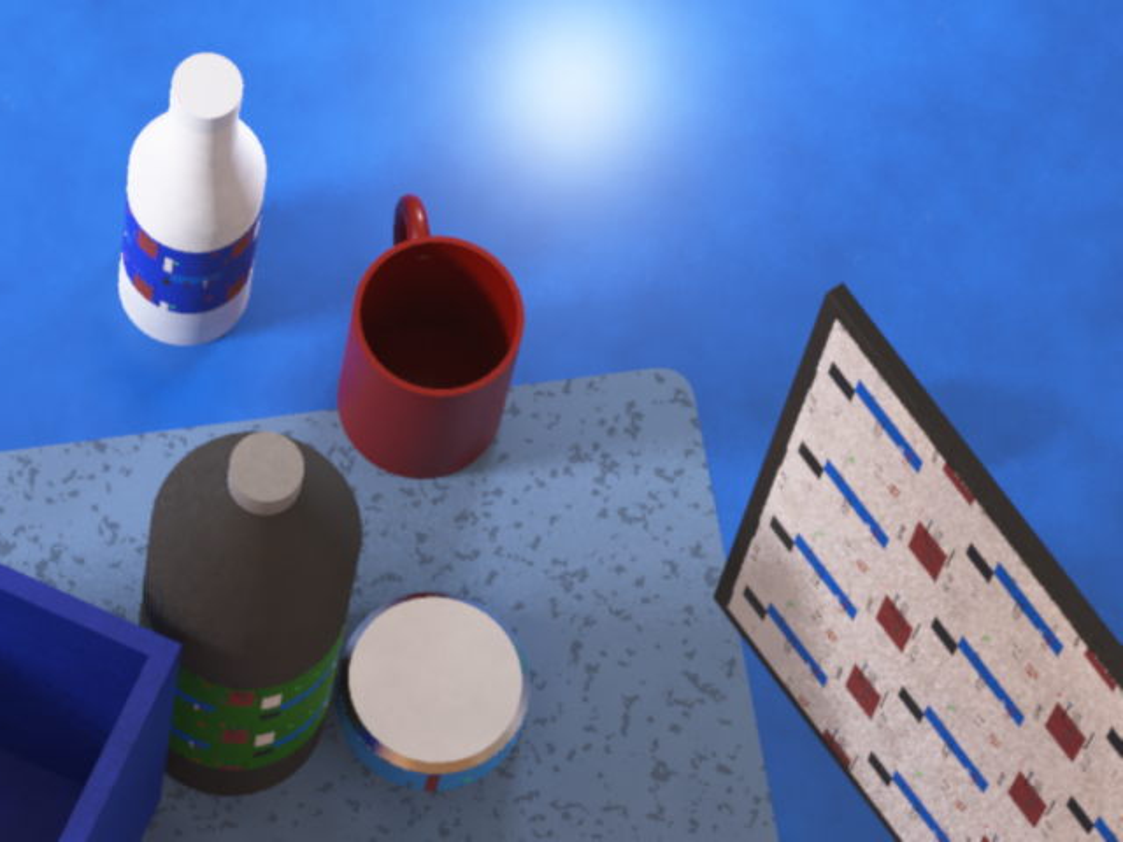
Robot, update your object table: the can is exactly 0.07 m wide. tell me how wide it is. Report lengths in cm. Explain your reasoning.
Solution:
Physical size ≈ 7.0 cm, as given
So the width is 7.0 cm.
